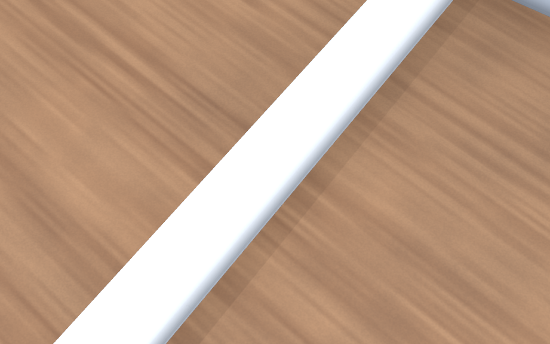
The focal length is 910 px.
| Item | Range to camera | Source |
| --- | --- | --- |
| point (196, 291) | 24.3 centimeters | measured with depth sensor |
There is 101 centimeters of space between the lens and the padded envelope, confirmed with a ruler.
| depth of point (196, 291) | 24.3 centimeters. |
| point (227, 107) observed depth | 30 centimeters. |
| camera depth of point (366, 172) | 28.5 centimeters. |
